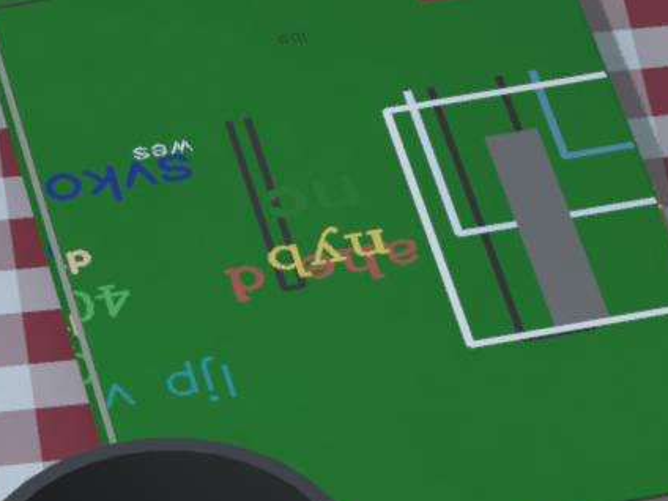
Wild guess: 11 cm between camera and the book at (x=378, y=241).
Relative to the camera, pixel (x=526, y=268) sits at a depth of 120.2 cm.
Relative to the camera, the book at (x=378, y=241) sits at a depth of 120.8 cm.
